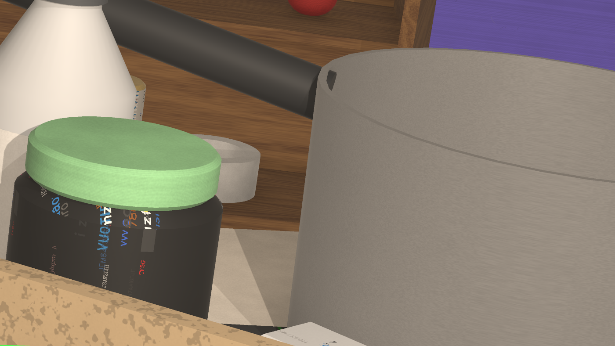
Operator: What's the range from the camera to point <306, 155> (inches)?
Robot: 107.9 in
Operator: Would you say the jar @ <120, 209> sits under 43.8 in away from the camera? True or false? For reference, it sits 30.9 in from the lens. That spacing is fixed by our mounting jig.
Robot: true
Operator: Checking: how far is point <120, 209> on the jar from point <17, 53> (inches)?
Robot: 3.9 in
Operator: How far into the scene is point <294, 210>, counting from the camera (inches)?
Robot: 101.8 in
